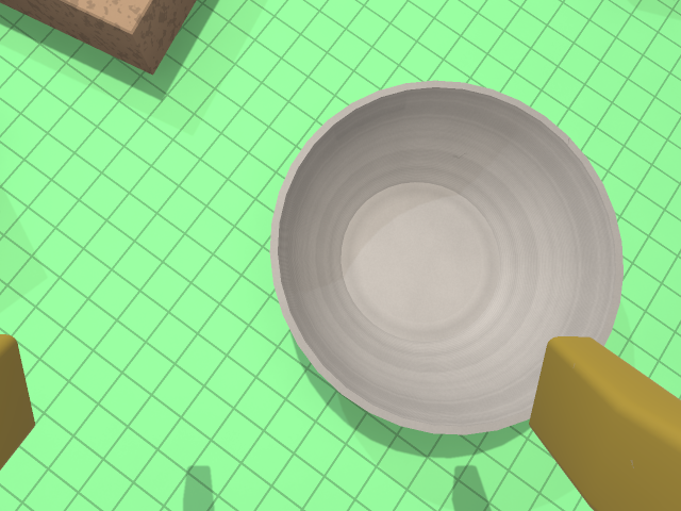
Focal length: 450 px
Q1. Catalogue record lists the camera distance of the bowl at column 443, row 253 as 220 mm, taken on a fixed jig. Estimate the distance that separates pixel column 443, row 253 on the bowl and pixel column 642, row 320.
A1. 103 mm

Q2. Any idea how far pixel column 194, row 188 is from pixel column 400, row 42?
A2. 132 mm

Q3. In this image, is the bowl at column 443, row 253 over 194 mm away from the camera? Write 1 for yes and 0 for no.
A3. 1

